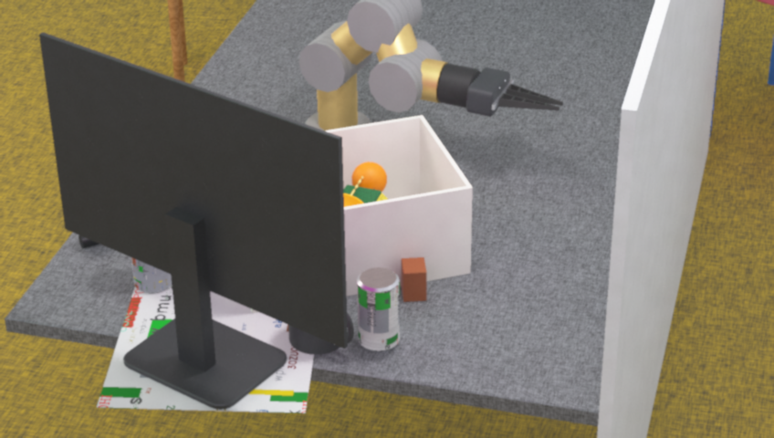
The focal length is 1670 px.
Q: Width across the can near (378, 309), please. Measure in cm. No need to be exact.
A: 6 centimetres.
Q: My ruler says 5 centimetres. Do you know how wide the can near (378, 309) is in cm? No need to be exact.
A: 5 centimetres.
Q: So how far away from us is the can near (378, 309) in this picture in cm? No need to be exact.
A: 202 centimetres.
